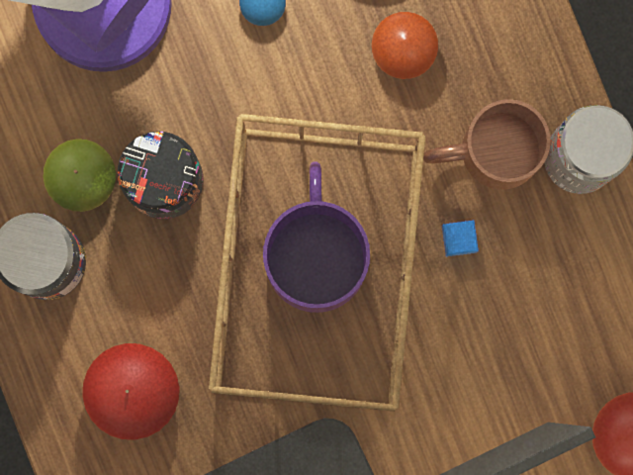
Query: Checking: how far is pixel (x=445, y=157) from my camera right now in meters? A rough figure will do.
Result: 2.1 m
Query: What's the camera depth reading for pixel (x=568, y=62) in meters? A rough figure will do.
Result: 2.1 m
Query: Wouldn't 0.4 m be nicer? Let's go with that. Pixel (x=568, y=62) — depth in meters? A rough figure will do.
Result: 2.1 m
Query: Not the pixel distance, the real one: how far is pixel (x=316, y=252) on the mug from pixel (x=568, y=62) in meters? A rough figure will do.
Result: 0.3 m
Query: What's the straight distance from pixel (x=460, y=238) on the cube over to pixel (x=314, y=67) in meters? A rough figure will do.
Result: 0.2 m
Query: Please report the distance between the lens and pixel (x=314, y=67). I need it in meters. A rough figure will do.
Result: 2.1 m
